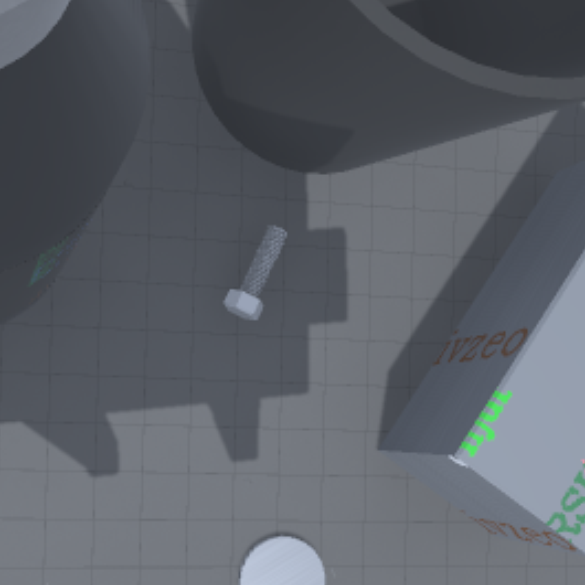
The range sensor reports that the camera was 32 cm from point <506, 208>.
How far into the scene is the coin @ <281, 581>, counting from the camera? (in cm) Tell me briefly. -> Depth: 28 cm.
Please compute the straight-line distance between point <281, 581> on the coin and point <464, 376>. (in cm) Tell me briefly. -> 7.9 cm
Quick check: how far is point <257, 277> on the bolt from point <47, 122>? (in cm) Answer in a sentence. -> It comes to 15.4 cm.
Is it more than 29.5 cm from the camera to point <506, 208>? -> yes
